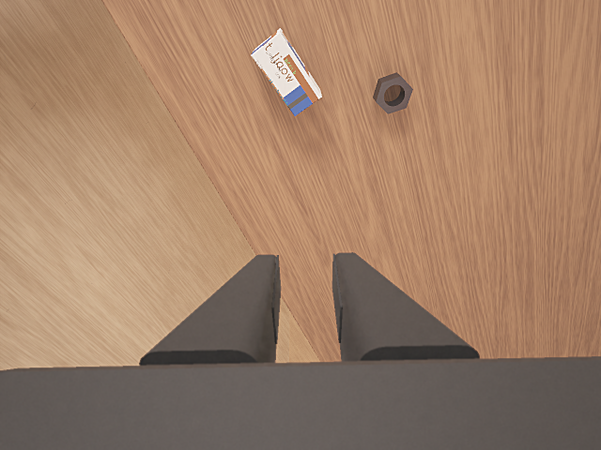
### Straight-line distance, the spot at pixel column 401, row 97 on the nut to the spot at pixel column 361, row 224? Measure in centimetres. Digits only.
16.4

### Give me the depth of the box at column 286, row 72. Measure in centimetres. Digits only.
31.5

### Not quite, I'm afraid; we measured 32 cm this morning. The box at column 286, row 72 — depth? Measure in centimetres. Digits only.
32

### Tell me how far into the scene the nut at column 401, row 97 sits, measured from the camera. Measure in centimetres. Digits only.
35.7

